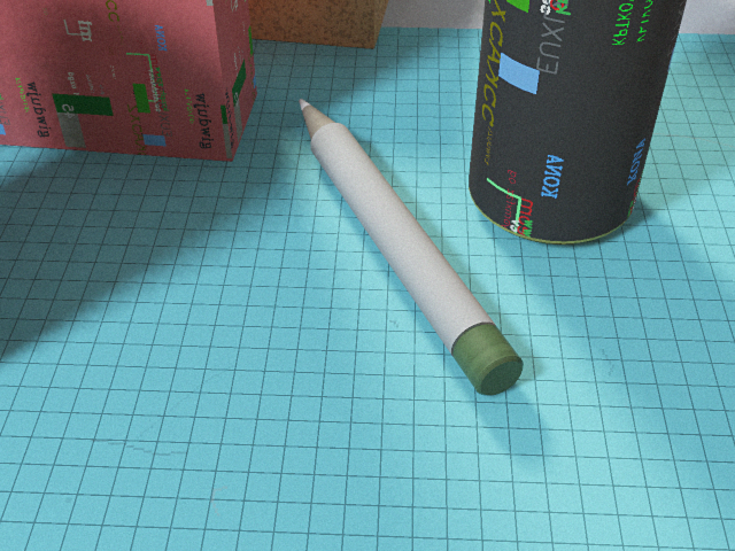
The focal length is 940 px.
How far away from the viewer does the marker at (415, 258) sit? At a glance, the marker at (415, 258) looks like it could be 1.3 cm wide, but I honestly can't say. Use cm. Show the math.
True size ≈ 1.4 cm
Endpoints: (385, 258), (422, 229)
Size in pixels = sqrt((422 - 385)^2 + (258 - 229)^2) = 47 px
Distance = focal length * true size / size in pixels = 940 * 1.4 / 47 = 28.0 cm
